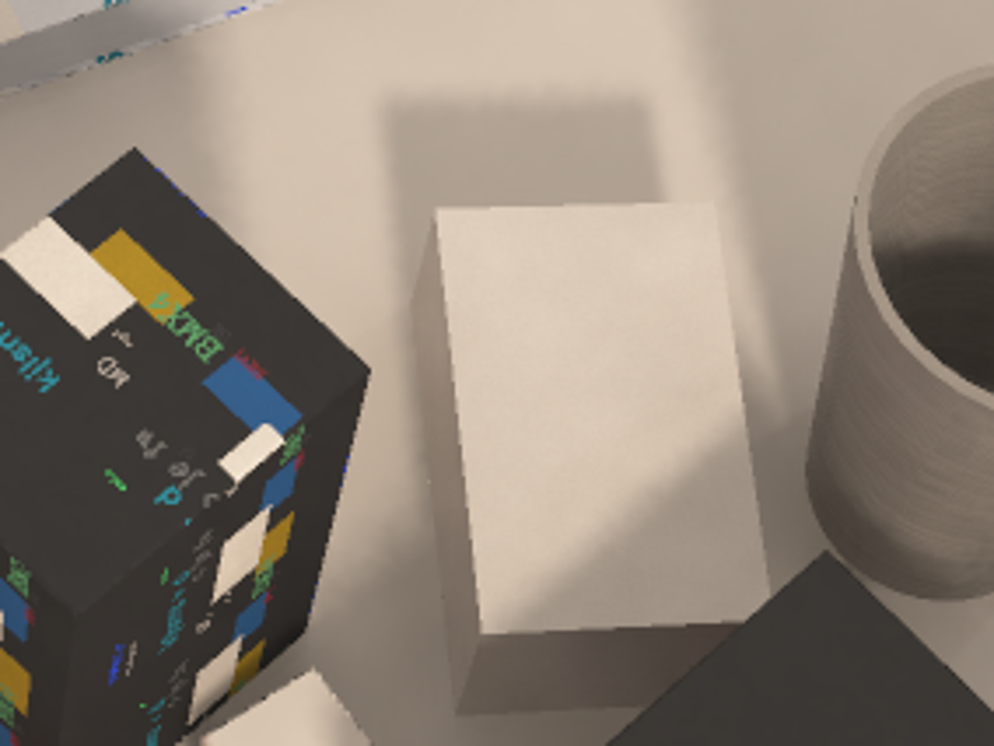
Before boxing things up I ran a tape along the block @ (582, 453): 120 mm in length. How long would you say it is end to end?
120 mm
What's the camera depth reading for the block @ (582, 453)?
1041 mm
